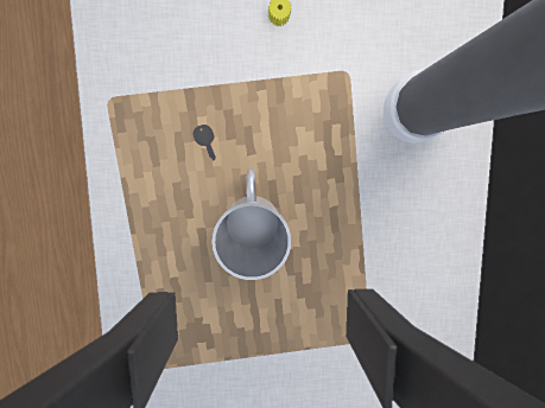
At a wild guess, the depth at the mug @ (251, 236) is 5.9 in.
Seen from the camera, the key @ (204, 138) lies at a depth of 13.4 in.
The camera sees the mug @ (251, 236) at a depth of 14 in.
